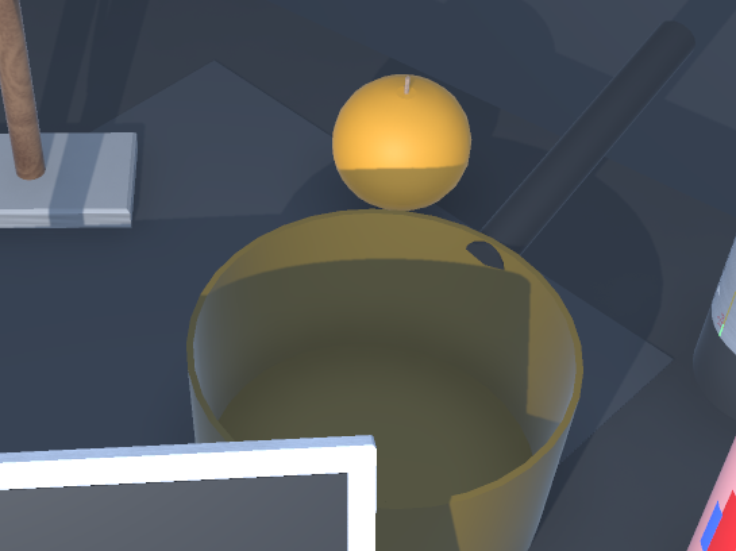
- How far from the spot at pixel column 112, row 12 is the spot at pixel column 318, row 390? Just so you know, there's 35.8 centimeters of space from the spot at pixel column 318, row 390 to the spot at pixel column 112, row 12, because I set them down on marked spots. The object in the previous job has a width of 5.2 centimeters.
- It comes to 35.8 centimeters.
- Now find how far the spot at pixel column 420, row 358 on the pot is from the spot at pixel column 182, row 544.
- It comes to 29.2 centimeters.
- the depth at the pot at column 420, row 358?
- Depth: 70.2 centimeters.
